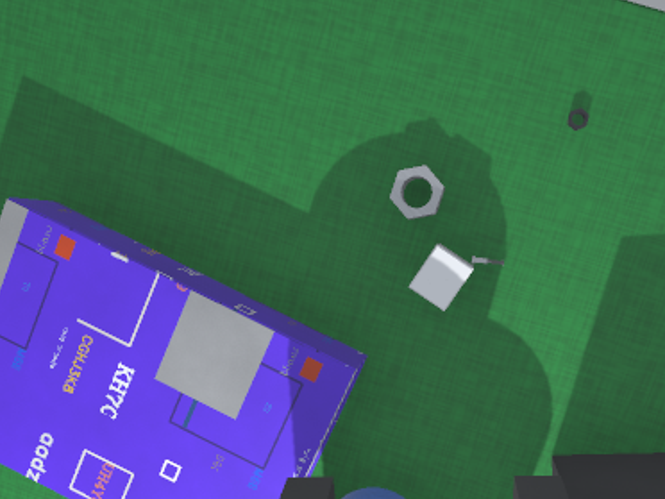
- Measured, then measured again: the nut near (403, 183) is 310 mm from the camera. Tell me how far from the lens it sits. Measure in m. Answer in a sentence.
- The depth is 0.31 m.
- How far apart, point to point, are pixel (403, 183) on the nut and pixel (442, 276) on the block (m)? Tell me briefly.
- Straight line: 0.056 m.
